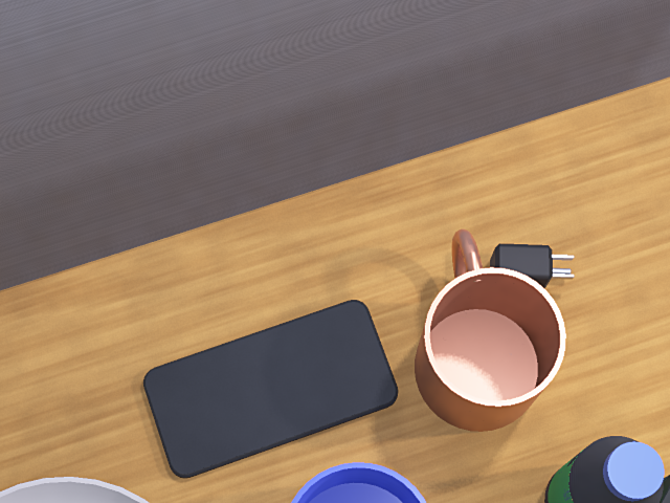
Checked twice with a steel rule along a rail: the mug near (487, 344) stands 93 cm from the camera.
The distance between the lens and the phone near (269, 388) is 92 cm.
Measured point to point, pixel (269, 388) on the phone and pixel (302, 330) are 4 cm apart.
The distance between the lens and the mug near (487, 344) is 93 cm.
